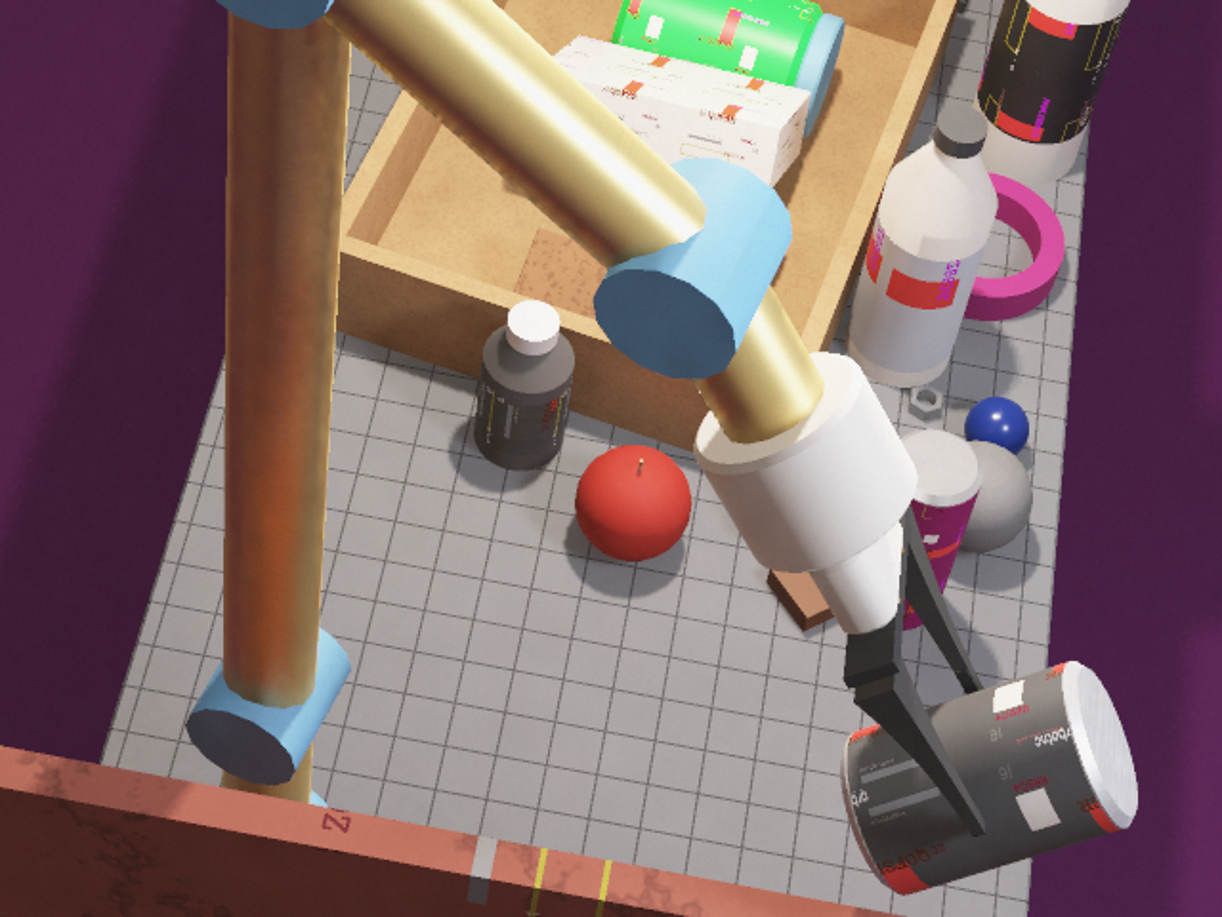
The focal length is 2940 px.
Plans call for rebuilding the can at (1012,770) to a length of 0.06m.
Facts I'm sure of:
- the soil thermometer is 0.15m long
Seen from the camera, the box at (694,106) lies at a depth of 1.8m.
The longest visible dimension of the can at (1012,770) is 0.12m.
